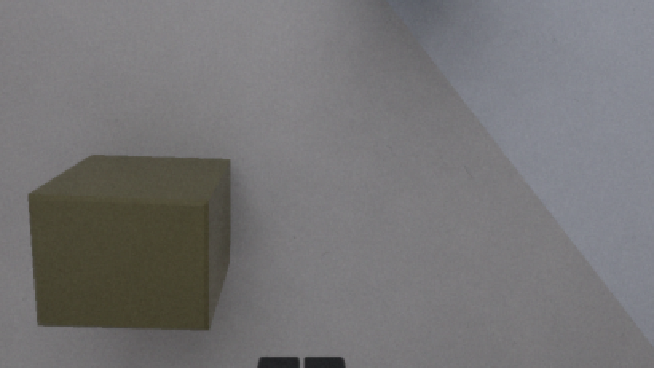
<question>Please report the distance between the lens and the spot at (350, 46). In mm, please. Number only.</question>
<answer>249</answer>
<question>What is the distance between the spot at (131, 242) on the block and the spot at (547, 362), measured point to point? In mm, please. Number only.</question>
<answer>196</answer>
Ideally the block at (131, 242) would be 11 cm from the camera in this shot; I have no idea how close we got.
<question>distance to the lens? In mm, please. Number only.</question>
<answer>198</answer>
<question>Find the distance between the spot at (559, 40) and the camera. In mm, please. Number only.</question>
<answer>253</answer>
